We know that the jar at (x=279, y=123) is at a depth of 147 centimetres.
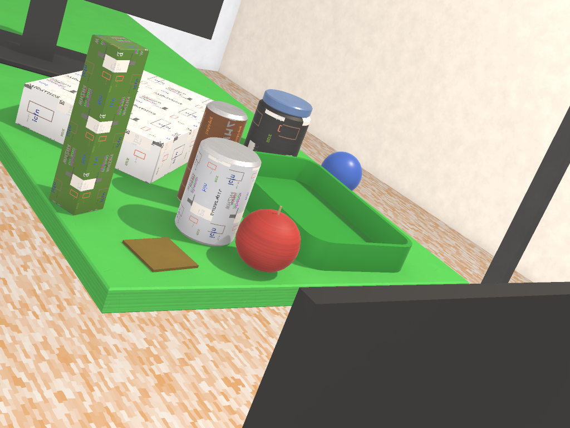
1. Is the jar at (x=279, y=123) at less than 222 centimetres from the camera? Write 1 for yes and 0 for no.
1
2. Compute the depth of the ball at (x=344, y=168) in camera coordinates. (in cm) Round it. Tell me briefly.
The depth is 144 centimetres.
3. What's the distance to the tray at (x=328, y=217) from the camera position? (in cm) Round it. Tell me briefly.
135 centimetres from the camera.
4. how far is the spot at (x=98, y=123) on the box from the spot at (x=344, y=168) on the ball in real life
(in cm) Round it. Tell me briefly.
Straight line: 56 centimetres.
